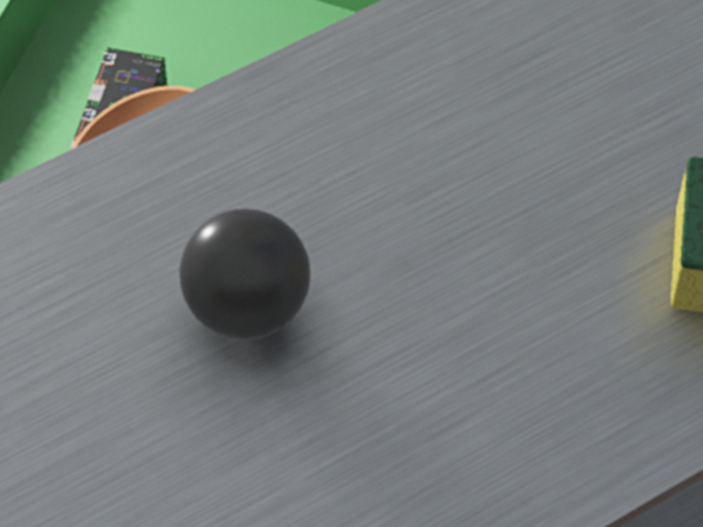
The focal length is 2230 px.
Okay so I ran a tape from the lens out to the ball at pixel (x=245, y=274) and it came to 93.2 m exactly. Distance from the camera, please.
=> Roughly 93.2 cm. The 93.2 m figure must have the wrong number or unit.
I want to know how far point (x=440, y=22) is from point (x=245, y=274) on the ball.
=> 20.6 cm.
